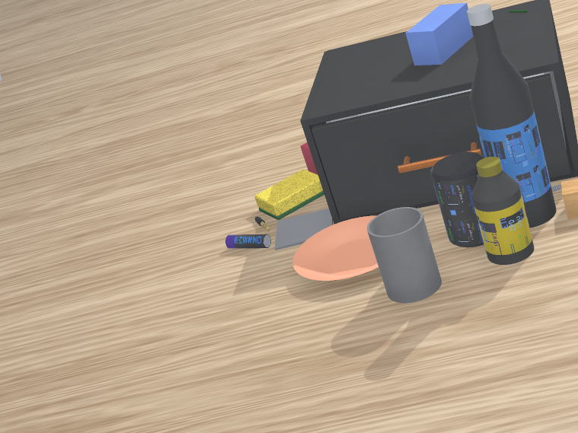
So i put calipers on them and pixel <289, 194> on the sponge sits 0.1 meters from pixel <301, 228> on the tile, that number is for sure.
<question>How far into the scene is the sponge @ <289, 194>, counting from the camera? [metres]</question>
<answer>2.16</answer>
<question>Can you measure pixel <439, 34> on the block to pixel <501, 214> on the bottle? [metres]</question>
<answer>0.42</answer>
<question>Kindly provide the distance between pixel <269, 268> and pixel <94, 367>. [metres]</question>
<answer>0.35</answer>
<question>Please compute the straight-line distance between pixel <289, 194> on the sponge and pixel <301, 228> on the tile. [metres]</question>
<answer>0.1</answer>
